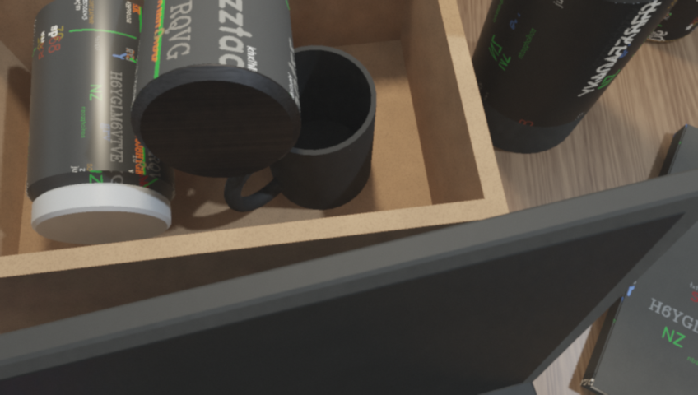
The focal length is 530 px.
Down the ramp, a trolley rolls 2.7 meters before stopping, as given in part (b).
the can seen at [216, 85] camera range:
0.21 meters
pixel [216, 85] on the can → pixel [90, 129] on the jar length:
0.1 meters
